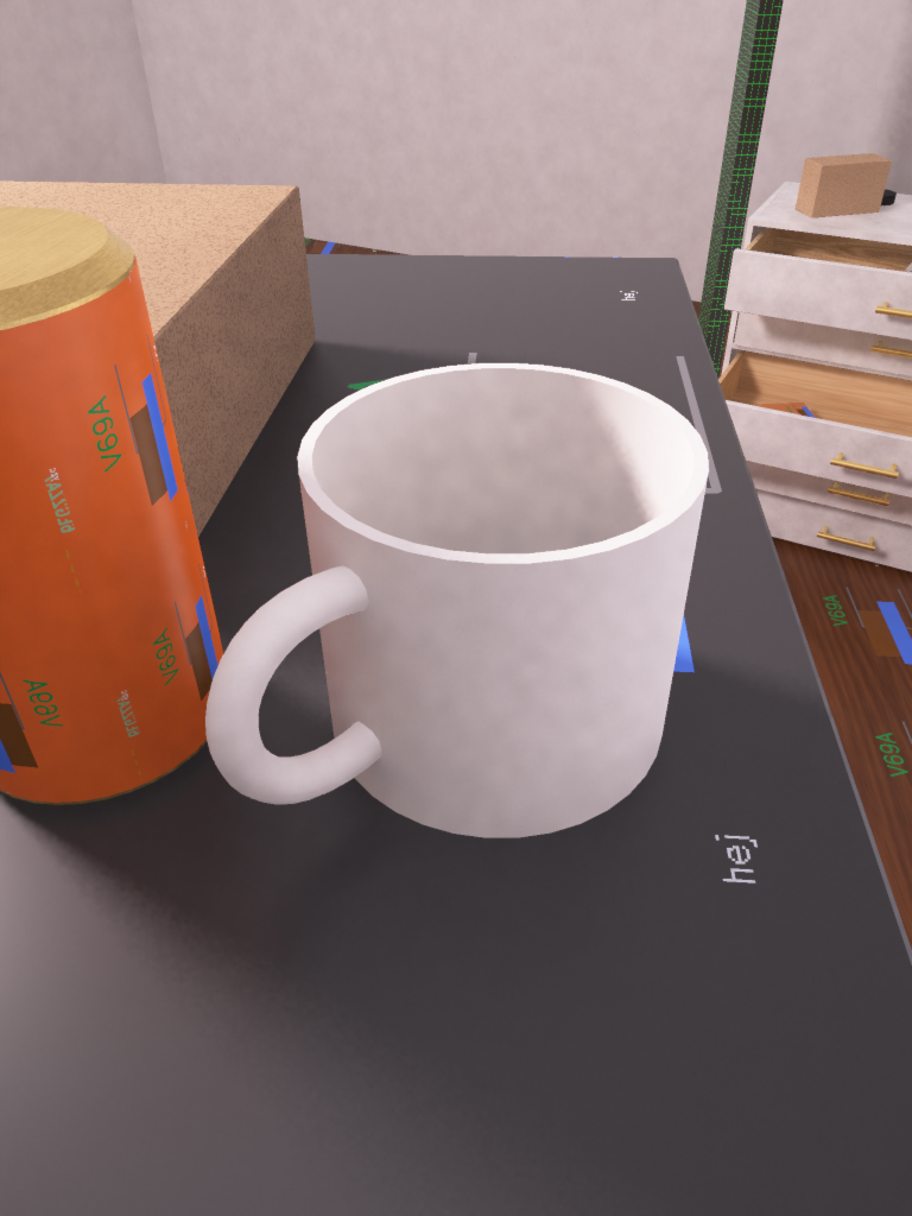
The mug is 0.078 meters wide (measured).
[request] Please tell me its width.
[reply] 0.078 meters
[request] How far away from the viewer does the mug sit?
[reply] 0.17 meters
